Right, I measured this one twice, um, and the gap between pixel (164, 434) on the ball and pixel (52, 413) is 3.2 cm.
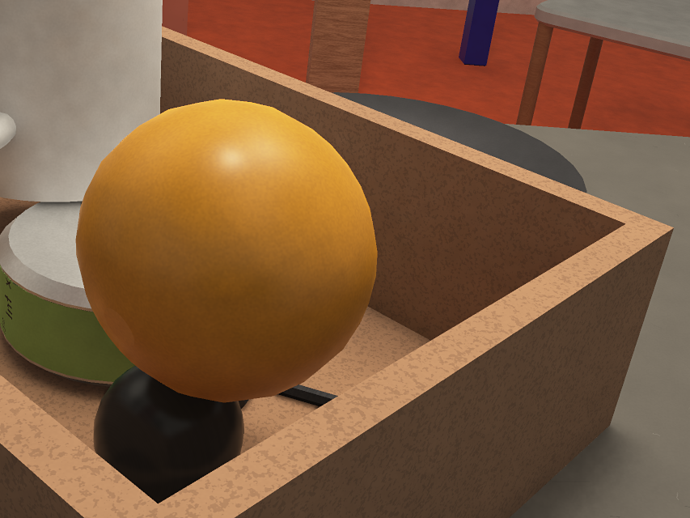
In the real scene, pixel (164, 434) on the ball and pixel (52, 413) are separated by 3.2 cm, point to point.
